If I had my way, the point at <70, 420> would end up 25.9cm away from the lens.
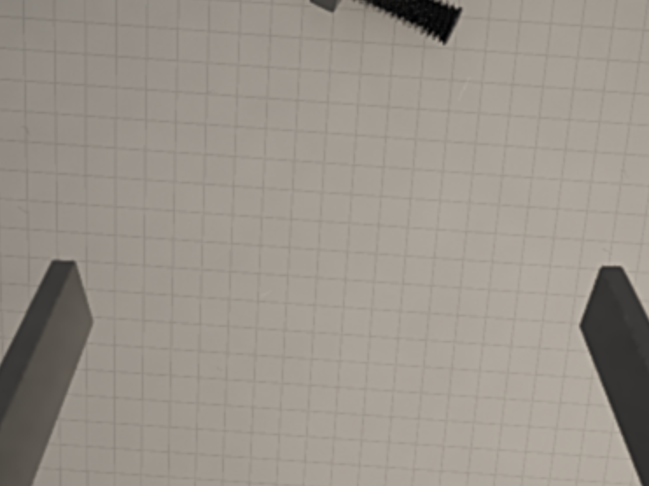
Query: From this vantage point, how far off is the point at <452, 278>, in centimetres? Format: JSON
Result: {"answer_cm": 21.2}
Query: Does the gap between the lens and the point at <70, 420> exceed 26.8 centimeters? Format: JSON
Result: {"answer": false}
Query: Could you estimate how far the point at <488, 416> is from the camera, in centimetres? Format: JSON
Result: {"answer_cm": 22.2}
